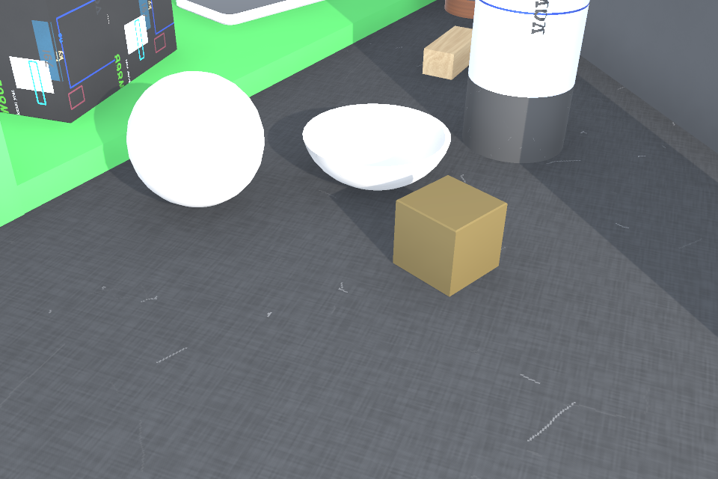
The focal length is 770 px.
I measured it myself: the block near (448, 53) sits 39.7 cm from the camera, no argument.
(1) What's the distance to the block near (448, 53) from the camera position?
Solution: 39.7 cm
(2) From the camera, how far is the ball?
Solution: 26.1 cm
